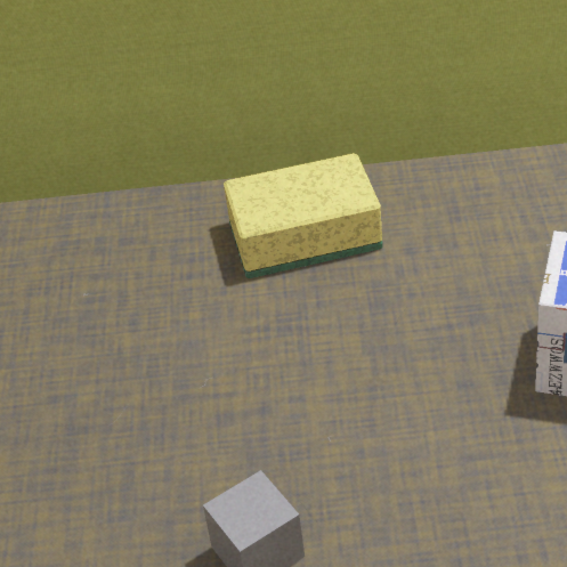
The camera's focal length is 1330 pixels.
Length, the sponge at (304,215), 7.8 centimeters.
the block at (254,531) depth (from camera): 54.2 centimeters.
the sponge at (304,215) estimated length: 7.8 centimeters.
